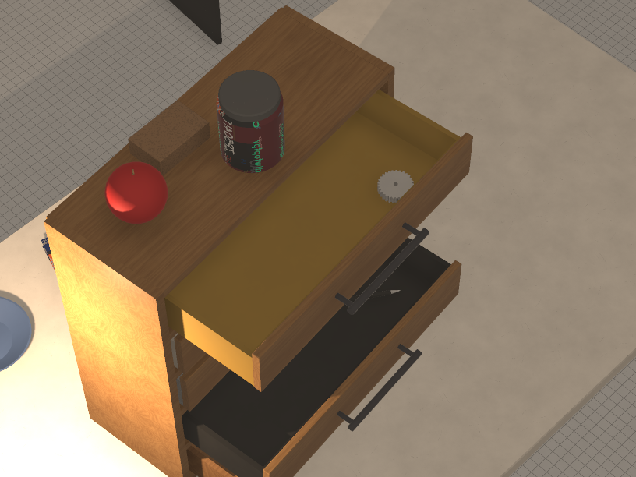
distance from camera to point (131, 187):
6.8 feet
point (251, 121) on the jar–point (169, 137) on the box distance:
0.5 feet
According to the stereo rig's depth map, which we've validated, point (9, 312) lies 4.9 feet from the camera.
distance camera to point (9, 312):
4.9 feet
